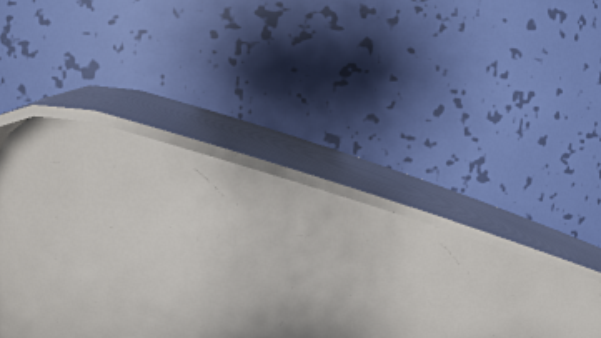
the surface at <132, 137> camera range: 10.5 cm.
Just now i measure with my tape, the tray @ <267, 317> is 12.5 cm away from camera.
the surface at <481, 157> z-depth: 11.7 cm.
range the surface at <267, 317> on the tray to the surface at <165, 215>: 4.1 cm.
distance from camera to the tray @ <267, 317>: 12.5 cm.
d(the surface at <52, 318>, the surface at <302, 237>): 8.4 cm.
